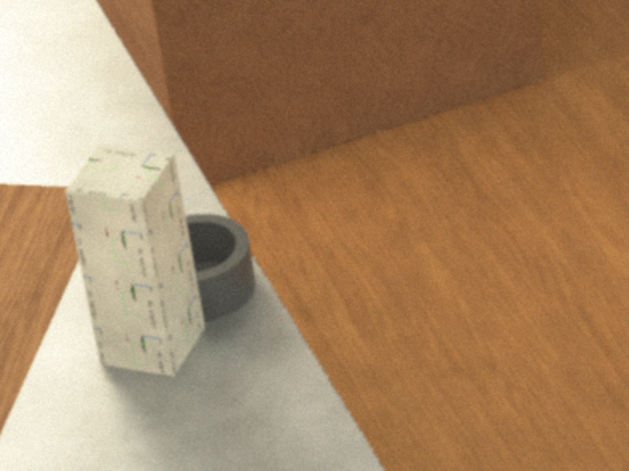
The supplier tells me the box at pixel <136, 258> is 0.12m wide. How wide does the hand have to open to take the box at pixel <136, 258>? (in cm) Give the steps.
Physical size: about 12.0 cm (as stated)
So the width is 12.0 cm.
